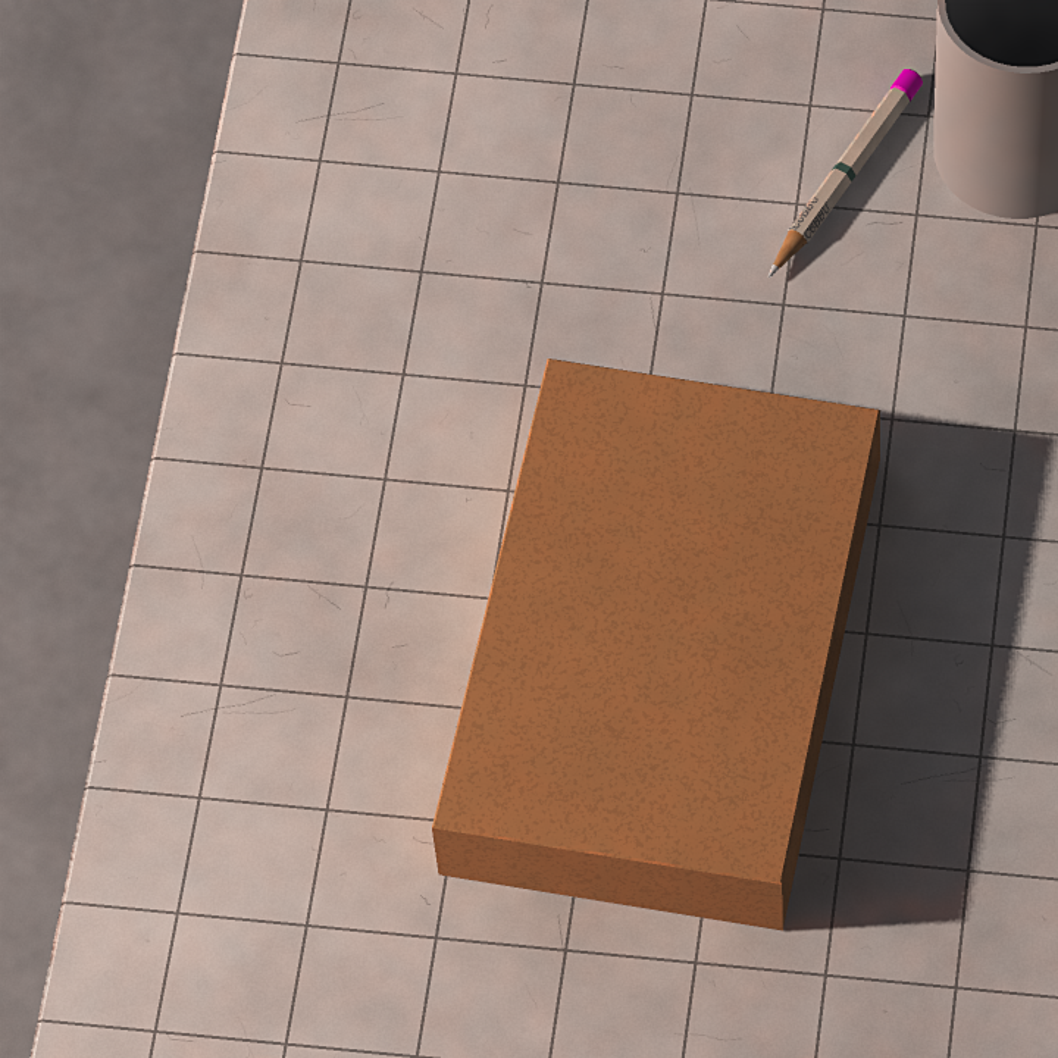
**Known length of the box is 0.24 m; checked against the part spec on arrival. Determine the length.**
0.24 m.

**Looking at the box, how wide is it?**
0.15 m.

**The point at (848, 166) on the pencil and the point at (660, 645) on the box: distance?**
0.28 m.

